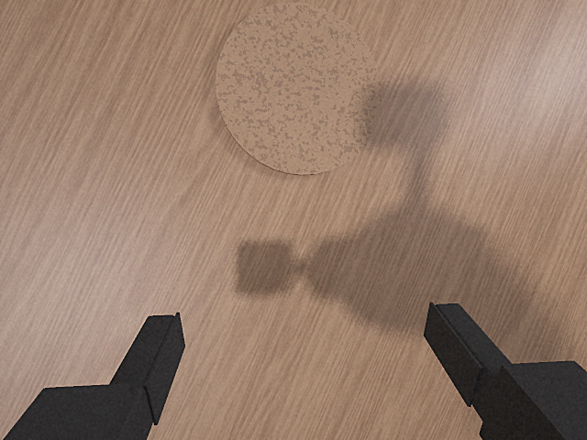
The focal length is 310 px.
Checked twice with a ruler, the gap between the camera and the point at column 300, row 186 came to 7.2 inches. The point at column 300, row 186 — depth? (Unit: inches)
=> 7.2 inches
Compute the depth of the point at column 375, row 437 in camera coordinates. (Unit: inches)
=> around 7.8 inches
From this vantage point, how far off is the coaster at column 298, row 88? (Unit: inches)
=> around 7 inches
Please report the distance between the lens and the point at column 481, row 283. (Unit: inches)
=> around 8.2 inches
